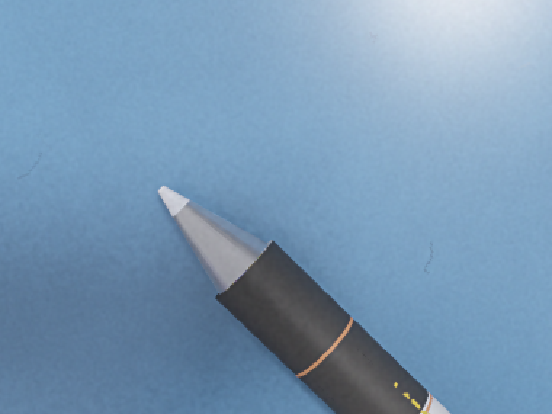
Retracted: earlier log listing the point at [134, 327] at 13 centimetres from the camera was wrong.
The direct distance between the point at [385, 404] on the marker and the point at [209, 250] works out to 4 centimetres.
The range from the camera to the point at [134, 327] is 17 centimetres.
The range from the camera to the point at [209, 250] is 15 centimetres.
